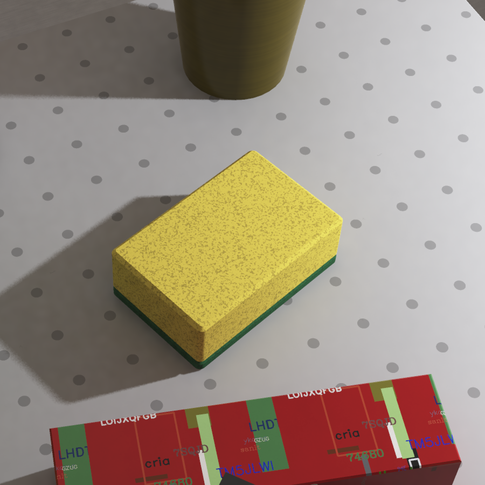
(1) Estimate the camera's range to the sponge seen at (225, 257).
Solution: 628 millimeters
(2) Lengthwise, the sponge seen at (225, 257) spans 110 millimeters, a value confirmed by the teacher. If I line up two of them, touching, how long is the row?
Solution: 220 millimeters
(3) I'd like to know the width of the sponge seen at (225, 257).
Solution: 76 millimeters
